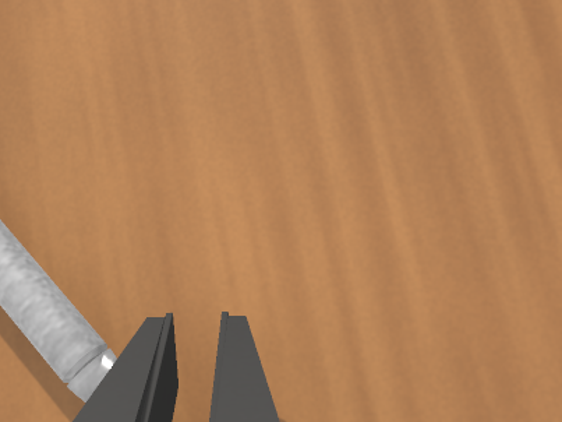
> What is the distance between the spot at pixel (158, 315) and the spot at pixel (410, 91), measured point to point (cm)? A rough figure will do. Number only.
5
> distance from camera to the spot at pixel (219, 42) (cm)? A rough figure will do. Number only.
10
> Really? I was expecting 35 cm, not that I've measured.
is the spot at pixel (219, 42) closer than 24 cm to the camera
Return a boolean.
true
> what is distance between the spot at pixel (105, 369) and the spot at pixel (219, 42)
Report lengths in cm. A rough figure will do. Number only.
5
